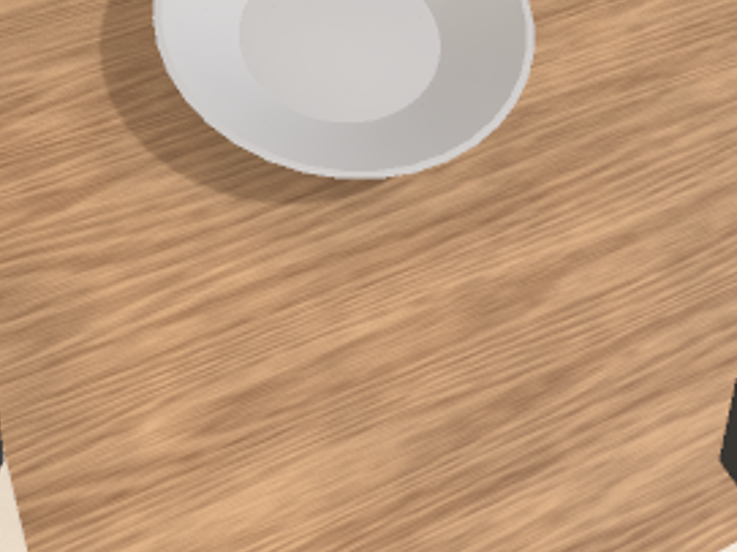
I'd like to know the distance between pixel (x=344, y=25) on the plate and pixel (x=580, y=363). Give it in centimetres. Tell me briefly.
About 15.3 centimeters.
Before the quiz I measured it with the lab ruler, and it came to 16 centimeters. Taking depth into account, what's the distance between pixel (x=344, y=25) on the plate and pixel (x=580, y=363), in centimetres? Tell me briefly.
The answer is 16 centimeters.
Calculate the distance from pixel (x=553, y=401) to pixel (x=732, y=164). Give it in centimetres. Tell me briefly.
I get 13 centimeters.
